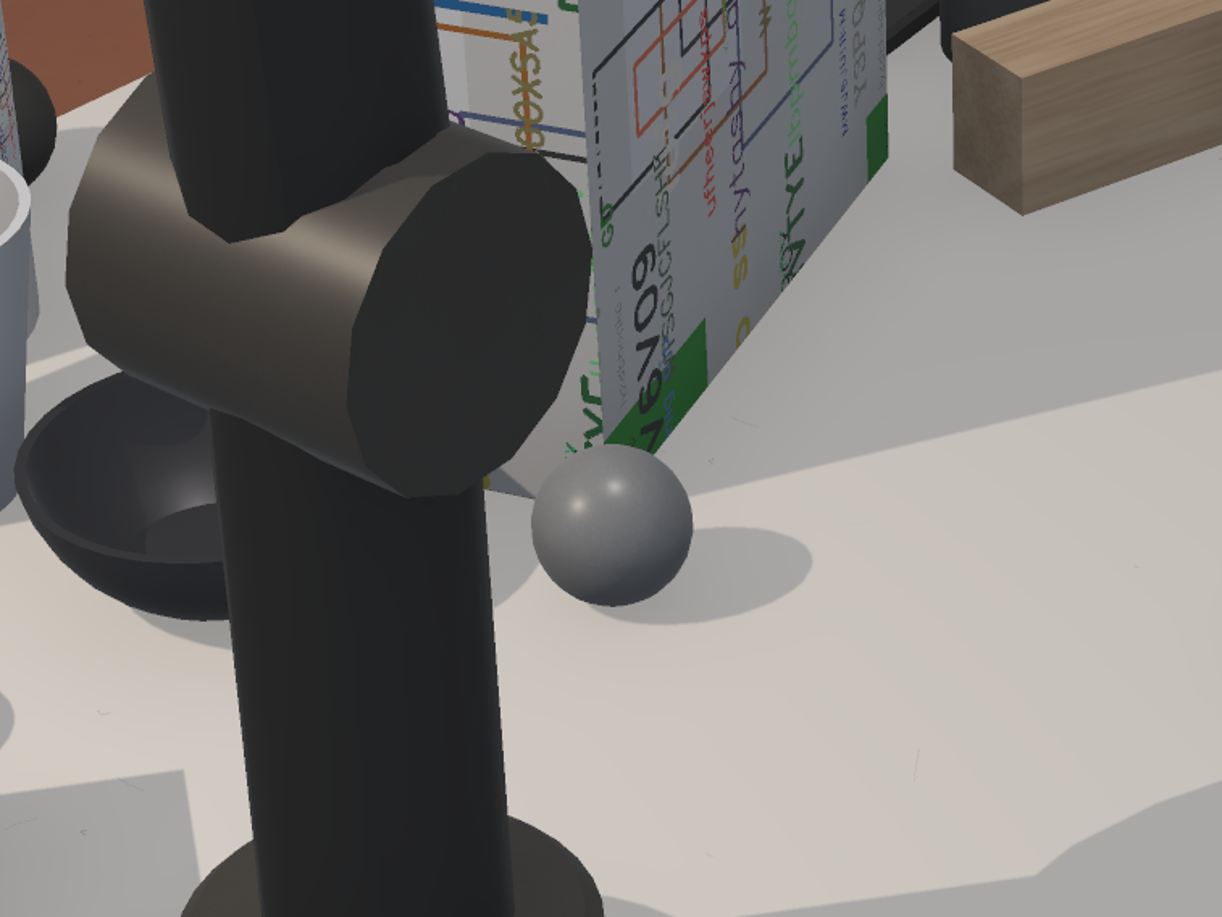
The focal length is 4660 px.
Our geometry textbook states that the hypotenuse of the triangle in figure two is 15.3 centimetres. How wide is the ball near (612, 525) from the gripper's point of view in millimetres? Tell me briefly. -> The true width of the ball near (612, 525) is 39 millimeters.
